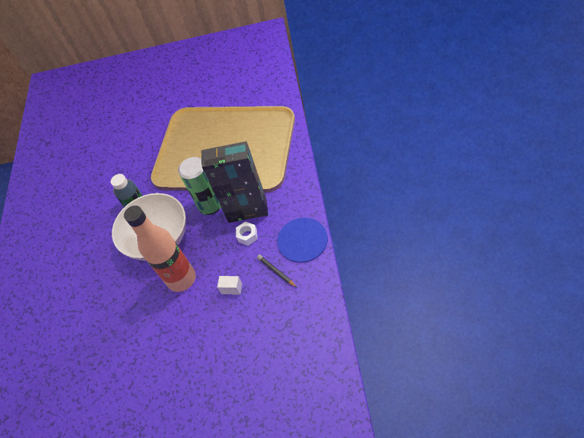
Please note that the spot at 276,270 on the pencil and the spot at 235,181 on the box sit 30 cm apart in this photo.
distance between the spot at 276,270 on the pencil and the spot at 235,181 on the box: 30 cm.
